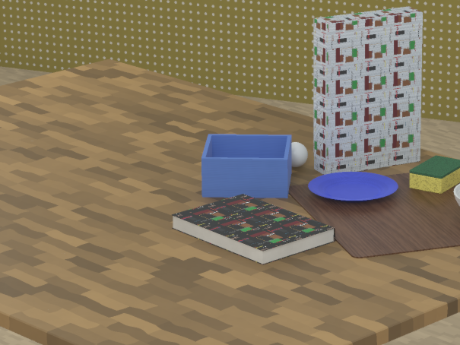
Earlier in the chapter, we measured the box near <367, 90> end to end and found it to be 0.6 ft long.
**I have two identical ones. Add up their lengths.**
That would be 1.2 ft.

